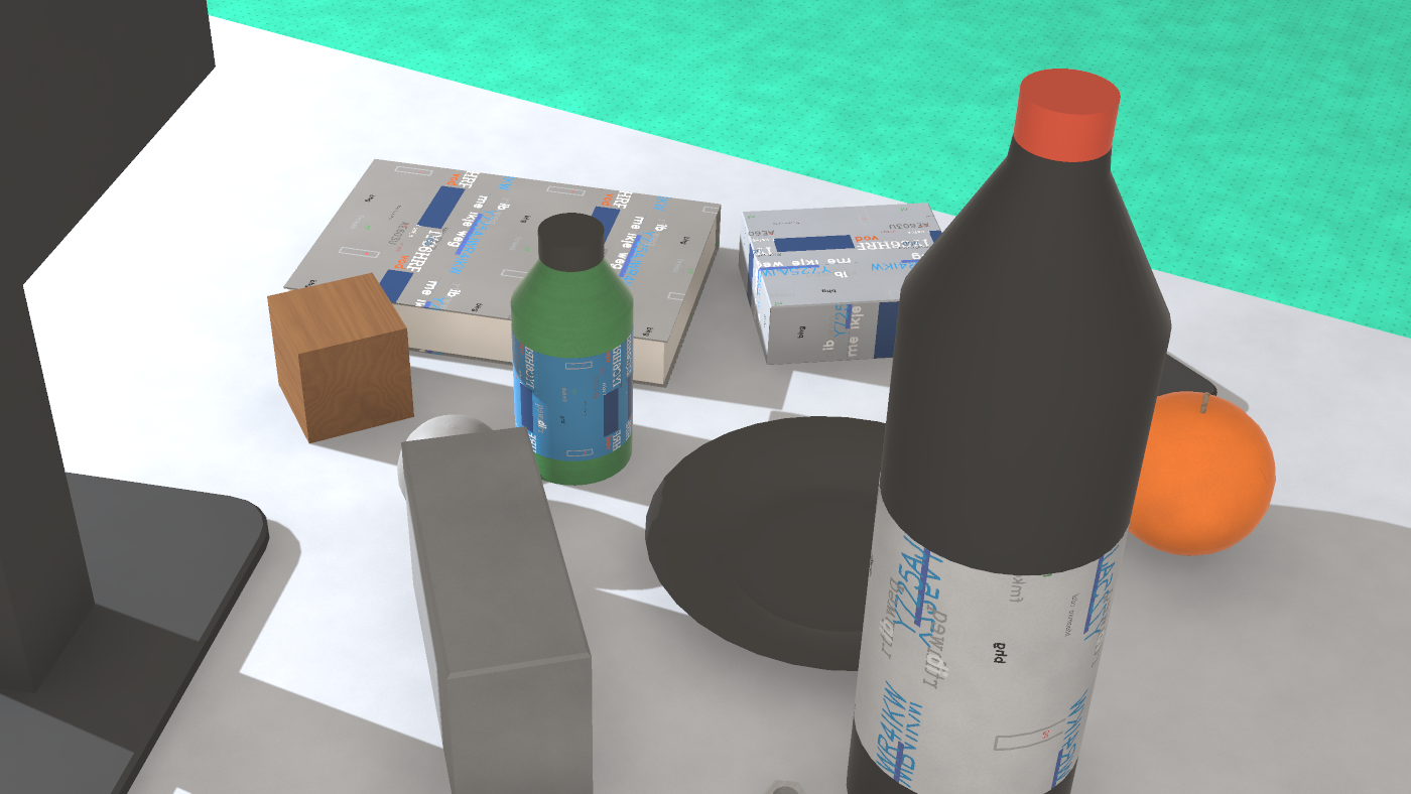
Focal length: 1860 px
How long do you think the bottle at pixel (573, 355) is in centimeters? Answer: Around 13.3 cm.
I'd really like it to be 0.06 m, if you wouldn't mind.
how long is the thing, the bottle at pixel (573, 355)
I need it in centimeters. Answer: Around 13.3 cm.
